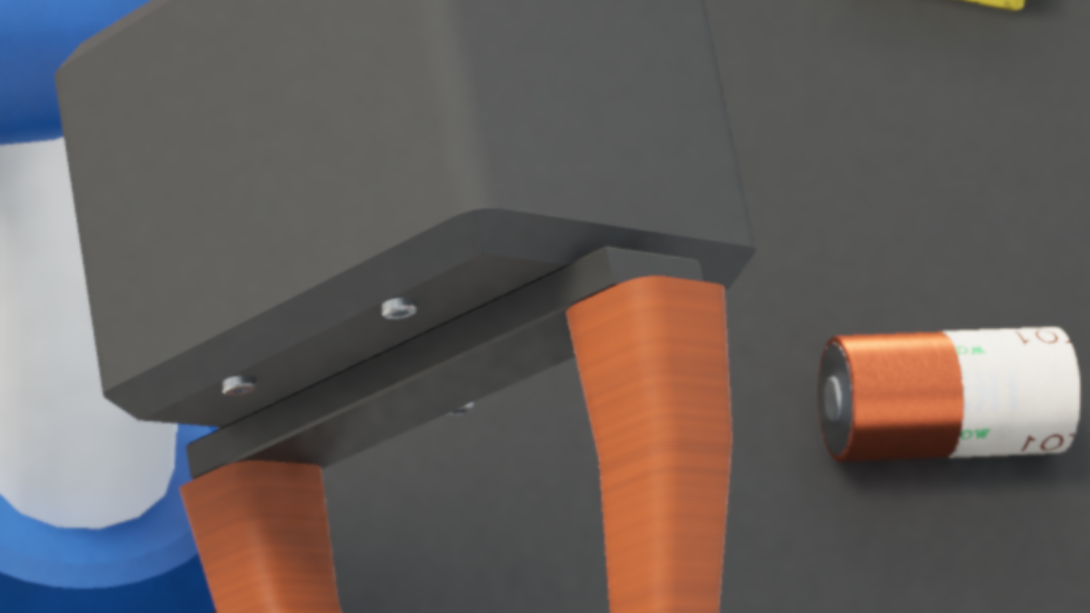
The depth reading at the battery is 34.9 inches.
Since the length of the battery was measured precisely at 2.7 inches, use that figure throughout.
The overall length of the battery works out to 2.7 inches.
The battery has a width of 1.3 inches.
